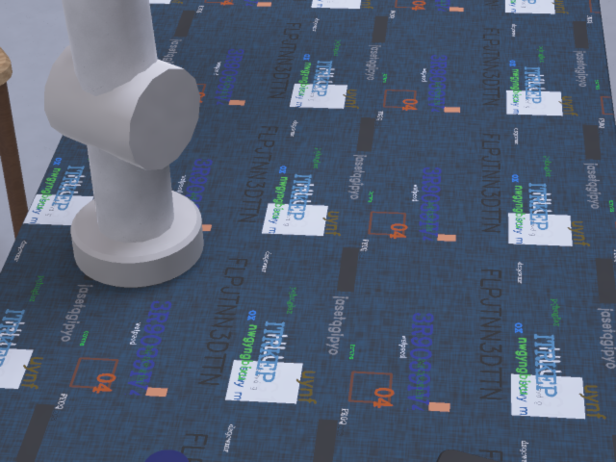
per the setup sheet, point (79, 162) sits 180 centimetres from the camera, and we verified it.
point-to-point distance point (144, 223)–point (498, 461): 48 centimetres.
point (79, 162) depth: 180 centimetres.
